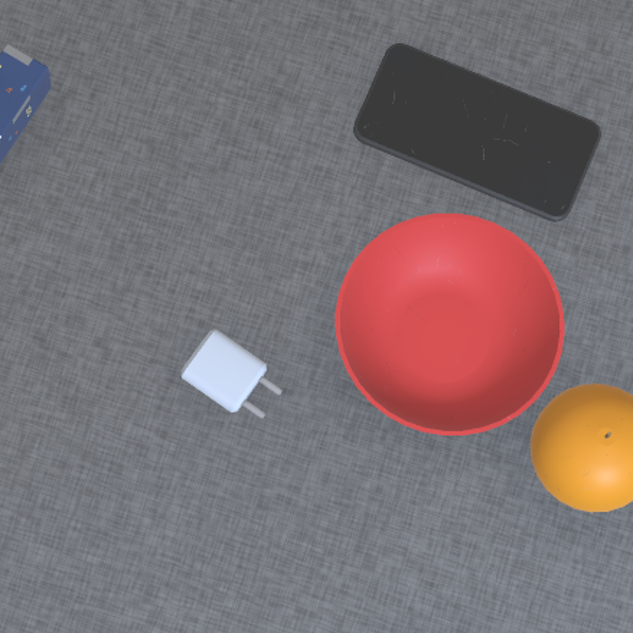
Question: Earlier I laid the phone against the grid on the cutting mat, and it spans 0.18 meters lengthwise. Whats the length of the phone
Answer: 0.18 meters

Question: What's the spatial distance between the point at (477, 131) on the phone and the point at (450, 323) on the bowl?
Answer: ~0.15 meters

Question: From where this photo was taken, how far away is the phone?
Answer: ~1.72 meters

